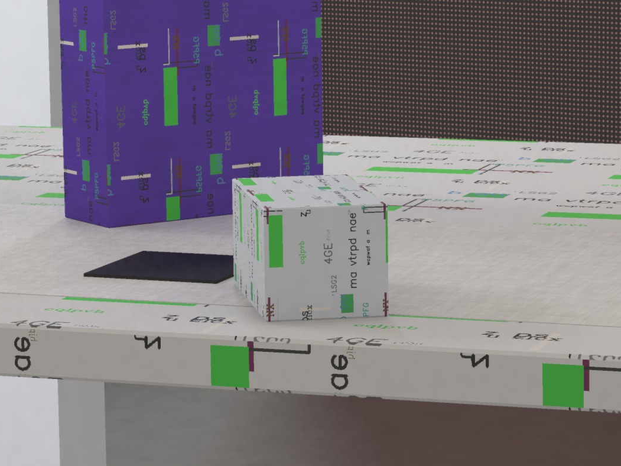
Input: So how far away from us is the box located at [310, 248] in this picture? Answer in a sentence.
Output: The camera is 1.67 metres from the box located at [310, 248].
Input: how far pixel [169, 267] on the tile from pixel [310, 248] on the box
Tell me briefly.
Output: 0.19 metres
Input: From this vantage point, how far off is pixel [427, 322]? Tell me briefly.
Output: About 1.67 metres from the camera.
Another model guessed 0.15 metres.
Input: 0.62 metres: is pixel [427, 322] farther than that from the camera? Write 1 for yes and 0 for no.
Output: 1
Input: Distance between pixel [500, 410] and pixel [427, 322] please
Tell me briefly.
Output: Roughly 3.75 metres.
